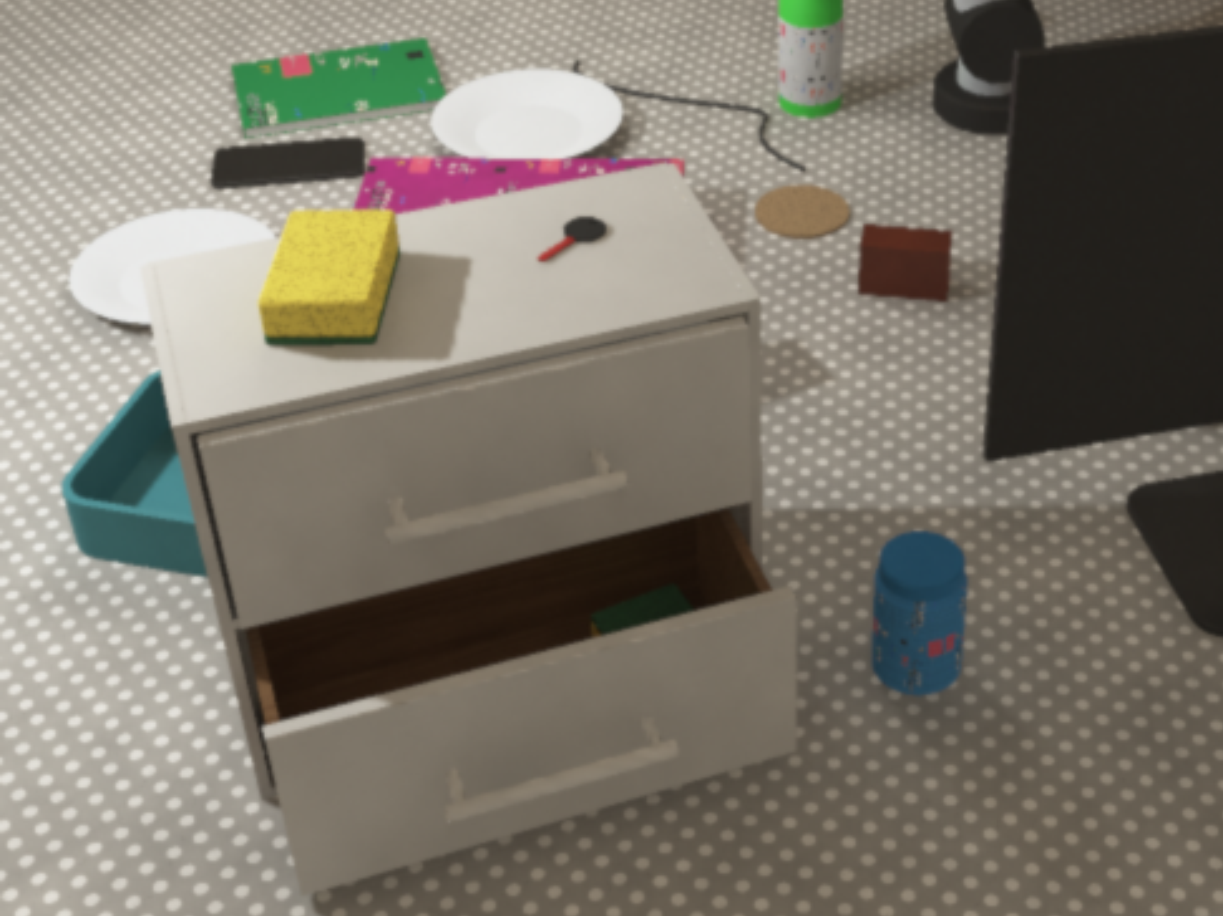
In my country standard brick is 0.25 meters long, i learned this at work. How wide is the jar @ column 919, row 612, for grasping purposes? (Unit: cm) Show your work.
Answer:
Distance ≈ 132.4 cm
Endpoints: (873, 611), (963, 614)
Size in the image = sqrt((963 - 873)^2 + (614 - 611)^2) = 90 px
Focal length ≈ 1930 px
Real size = distance * size in the image / focal length = 132.4 * 90 / 1930 = 6.2 cm
